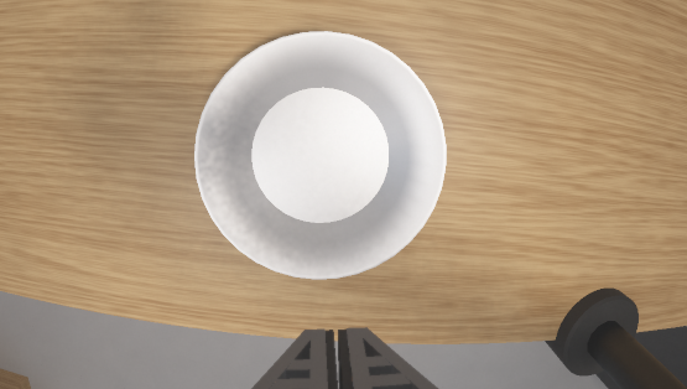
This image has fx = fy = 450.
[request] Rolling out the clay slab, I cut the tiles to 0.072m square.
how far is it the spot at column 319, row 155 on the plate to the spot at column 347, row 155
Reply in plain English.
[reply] Somewhere around 0.019m.
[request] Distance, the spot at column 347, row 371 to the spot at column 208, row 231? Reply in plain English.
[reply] Somewhere around 0.275m.
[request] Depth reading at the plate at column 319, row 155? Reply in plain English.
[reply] About 0.319m.
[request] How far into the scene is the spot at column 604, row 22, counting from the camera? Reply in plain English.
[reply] Estimated at 0.311m.
